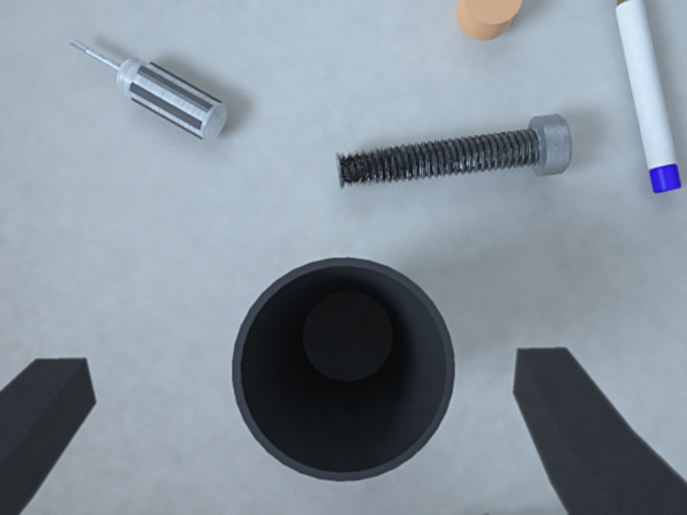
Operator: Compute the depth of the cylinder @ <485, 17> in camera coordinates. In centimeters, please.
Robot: ~29.6 centimetres
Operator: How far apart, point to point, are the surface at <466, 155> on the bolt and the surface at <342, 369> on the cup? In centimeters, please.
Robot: ~12.8 centimetres
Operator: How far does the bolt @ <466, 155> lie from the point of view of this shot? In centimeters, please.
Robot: ~29.3 centimetres
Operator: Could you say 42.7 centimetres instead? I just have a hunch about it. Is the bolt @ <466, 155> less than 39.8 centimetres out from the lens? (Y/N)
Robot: Y
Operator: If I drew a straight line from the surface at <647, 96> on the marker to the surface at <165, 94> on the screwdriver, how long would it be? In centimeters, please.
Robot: ~24.9 centimetres
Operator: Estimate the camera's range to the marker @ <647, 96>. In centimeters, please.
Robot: ~30.1 centimetres
